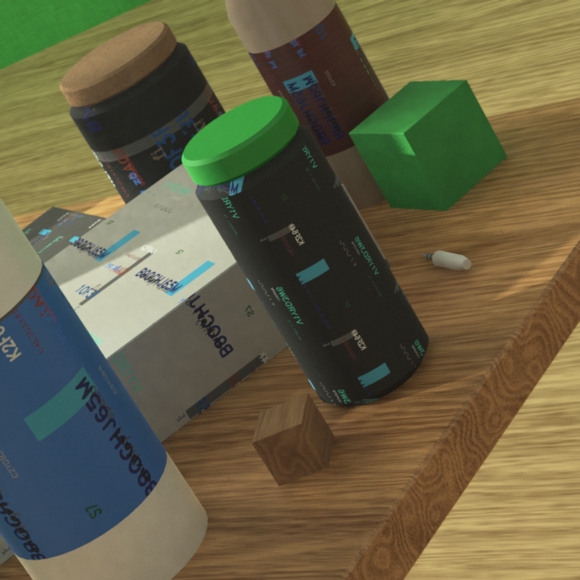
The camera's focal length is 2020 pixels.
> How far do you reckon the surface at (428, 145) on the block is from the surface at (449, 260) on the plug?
94 millimetres
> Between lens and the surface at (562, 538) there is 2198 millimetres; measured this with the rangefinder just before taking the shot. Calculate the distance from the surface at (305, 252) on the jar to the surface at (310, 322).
39 millimetres
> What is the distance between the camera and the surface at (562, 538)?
2198 millimetres
